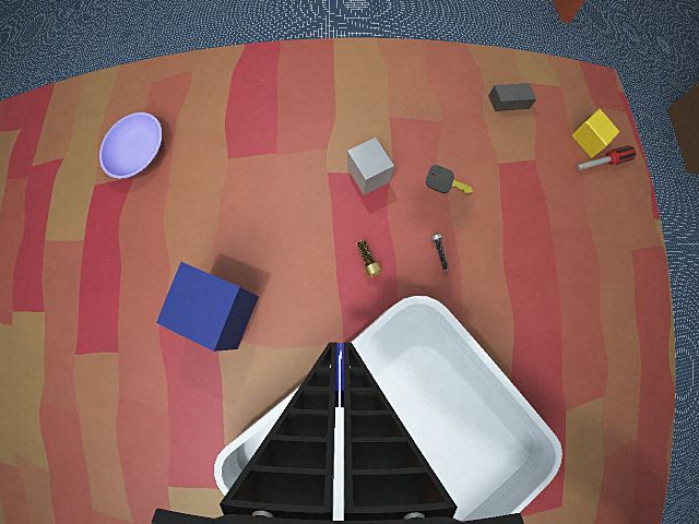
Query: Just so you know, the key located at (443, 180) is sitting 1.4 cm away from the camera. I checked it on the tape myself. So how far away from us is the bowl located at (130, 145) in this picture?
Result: 38.8 cm
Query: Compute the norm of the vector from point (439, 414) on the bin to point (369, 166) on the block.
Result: 23.8 cm
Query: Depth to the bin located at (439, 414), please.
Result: 33.9 cm
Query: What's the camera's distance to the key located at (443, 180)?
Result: I think there's been a mix-up: it looks like 38.3 cm, not 1.4 cm.
